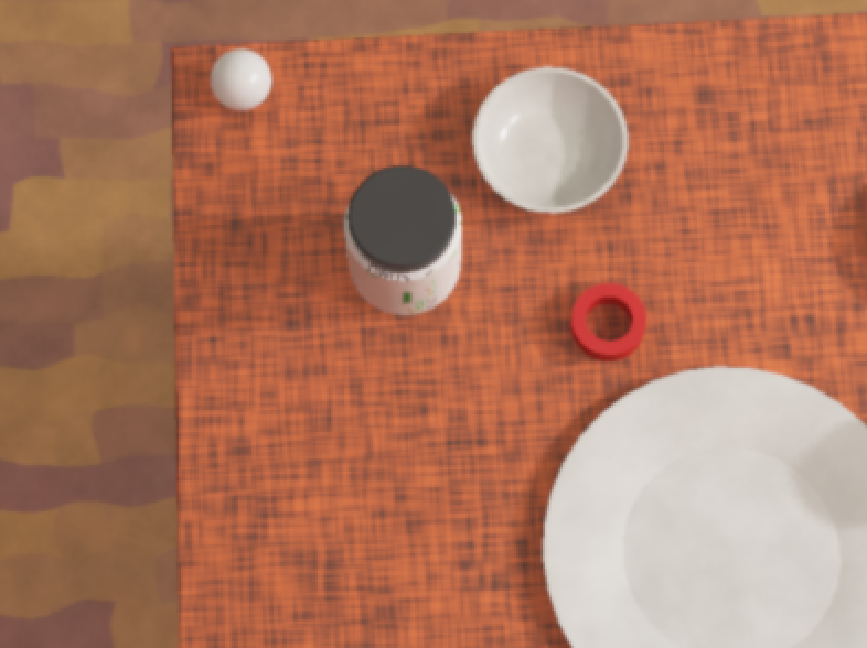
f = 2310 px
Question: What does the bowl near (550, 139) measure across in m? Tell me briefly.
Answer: The width of the bowl near (550, 139) is 0.1 m.

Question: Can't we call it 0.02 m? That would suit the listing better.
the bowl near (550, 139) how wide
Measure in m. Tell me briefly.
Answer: Edge to edge, the bowl near (550, 139) spans 0.1 m.

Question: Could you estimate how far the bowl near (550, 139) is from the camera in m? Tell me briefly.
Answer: The z-distance from the camera to the bowl near (550, 139) is 1.63 m.

